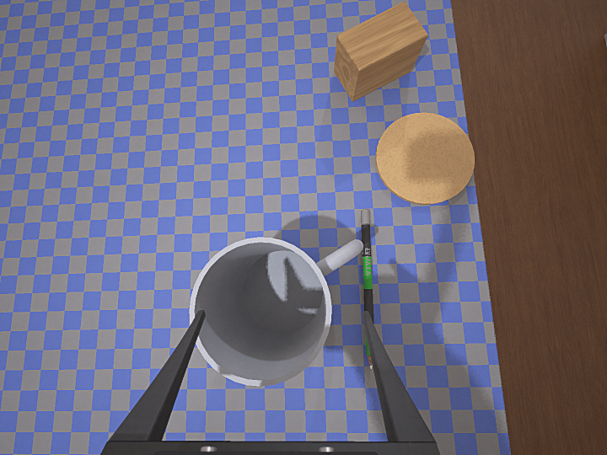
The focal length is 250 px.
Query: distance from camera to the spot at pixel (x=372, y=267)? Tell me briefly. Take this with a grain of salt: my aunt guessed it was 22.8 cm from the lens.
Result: About 24.1 cm from the camera.
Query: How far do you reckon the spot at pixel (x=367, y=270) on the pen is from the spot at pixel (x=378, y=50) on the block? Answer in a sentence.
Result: That's roughly 19.5 cm.
